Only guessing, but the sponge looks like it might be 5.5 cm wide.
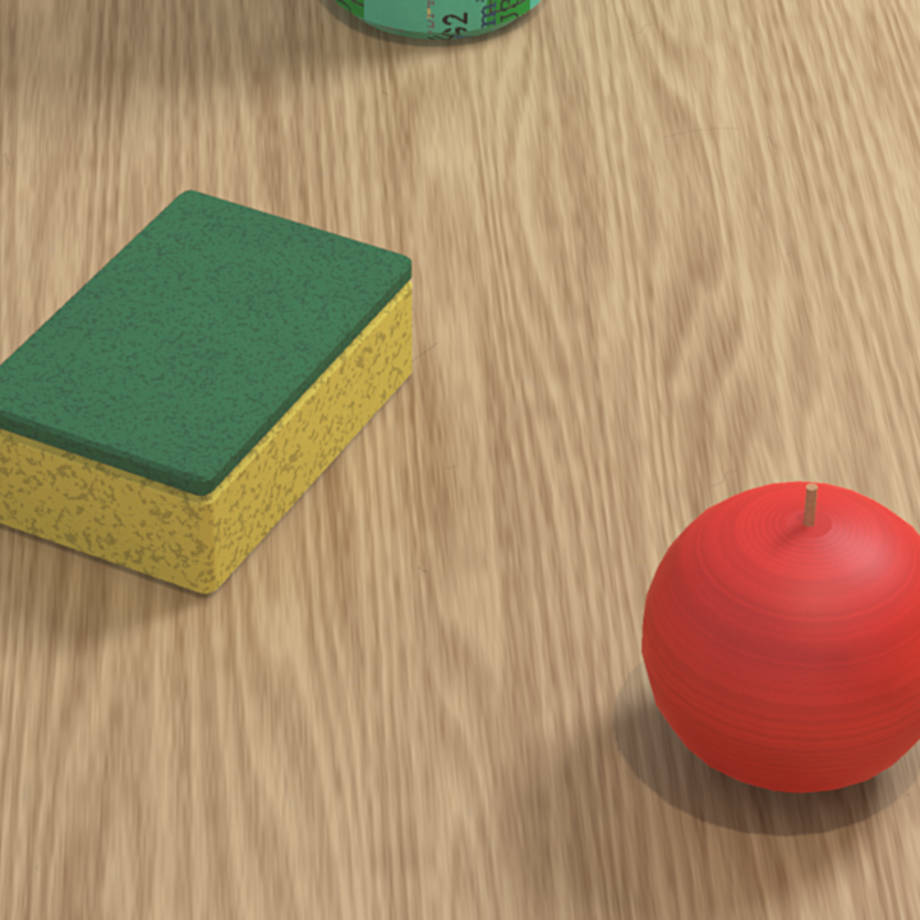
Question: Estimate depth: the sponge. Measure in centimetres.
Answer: 90.1

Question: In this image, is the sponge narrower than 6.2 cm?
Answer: no

